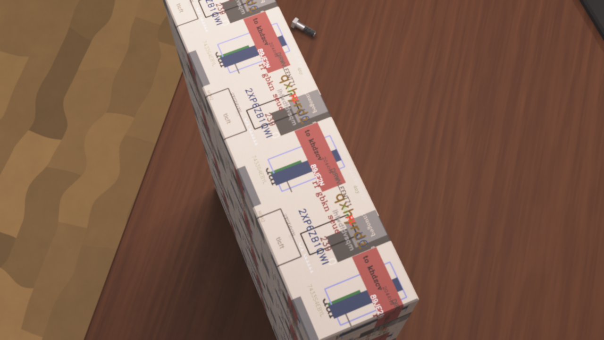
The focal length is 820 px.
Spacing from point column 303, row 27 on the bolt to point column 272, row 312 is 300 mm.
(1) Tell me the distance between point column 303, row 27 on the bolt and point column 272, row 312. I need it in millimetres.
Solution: 300 mm
